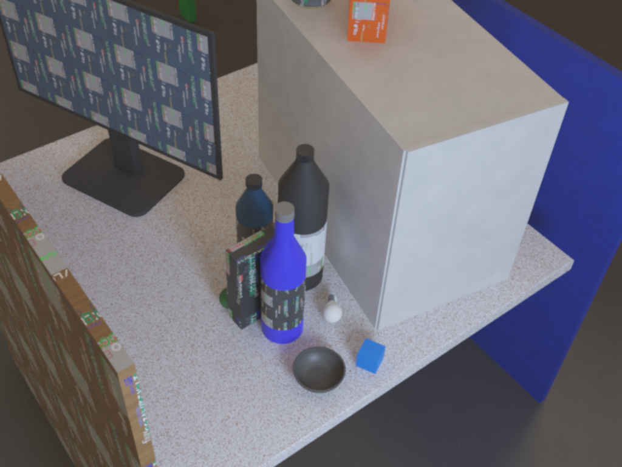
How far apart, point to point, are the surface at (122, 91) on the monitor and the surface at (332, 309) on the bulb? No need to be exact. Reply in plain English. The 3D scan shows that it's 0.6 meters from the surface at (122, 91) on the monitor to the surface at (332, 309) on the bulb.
That's given as 0.6 meters.
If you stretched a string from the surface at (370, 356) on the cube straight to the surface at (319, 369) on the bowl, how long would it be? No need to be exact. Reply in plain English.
0.1 meters
